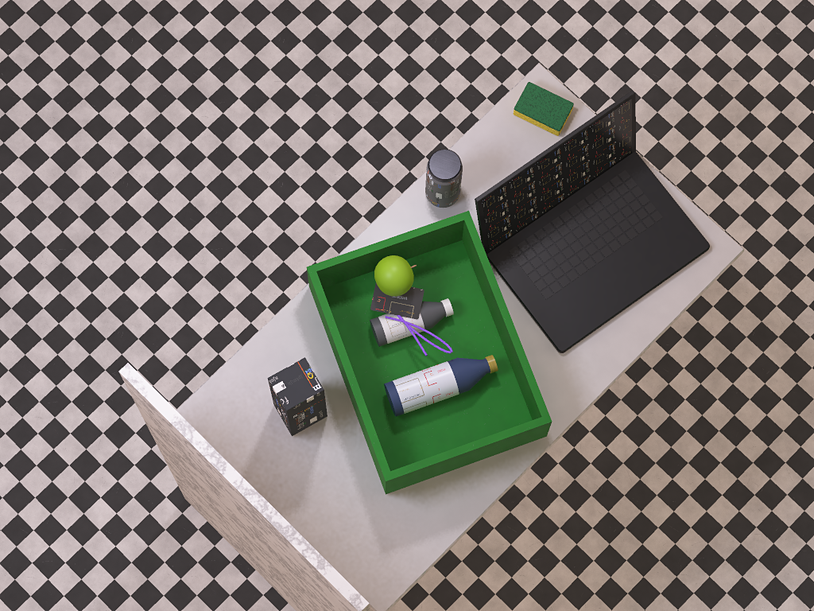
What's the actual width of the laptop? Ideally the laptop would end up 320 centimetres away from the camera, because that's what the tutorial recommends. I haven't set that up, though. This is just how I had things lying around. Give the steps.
Distance from the camera: about 368.9 cm
Edge pixels: (506, 284), (658, 179)
Size in the image = sqrt((658 - 506)^2 + (284 - 179)^2) = 185 px
Focal length: about 2060 px
Real size = distance from the camera * size in the image / focal length = 368.9 * 185 / 2060 = 33.1 cm
